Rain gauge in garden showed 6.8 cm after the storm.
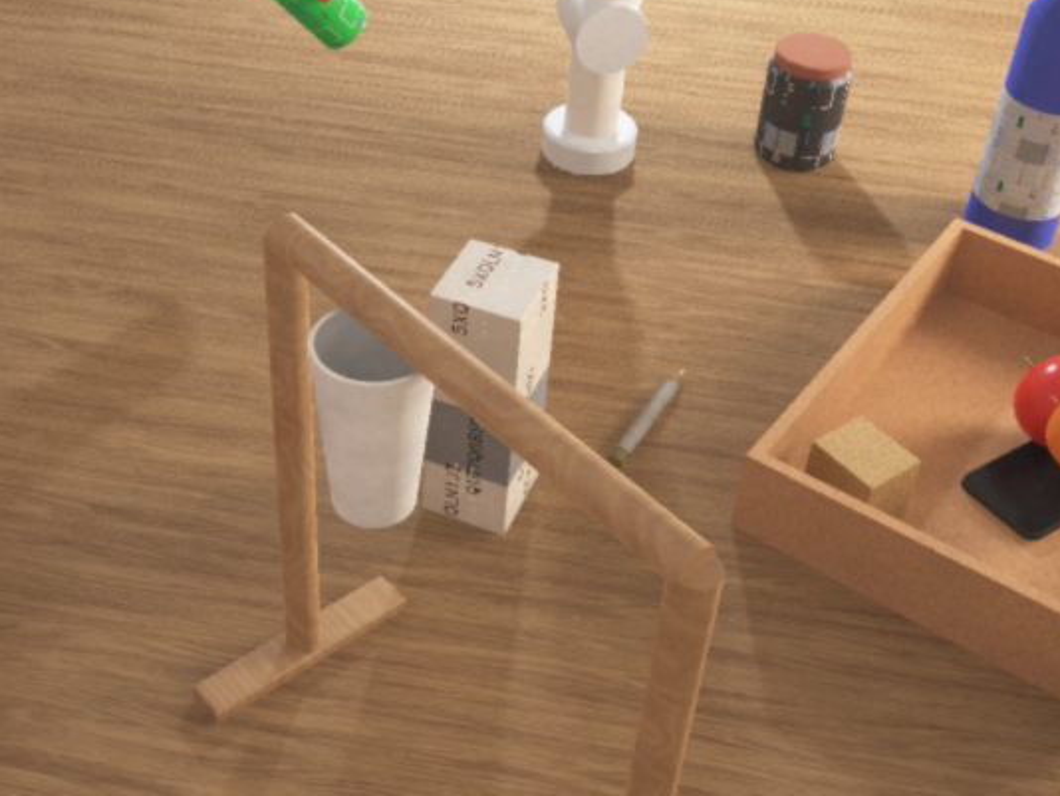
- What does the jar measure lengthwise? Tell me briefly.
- around 13.8 cm
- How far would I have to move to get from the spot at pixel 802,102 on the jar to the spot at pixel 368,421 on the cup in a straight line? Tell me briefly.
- Somewhere around 87.6 cm.
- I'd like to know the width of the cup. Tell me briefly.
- 5.8 cm, roughly.
